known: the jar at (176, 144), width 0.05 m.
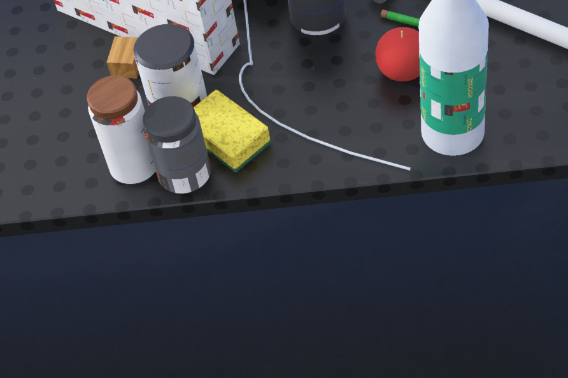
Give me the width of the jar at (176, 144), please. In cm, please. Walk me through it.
Physical span = 5.0 cm, as given
No estimate is needed, so the answer is 5.0 cm.
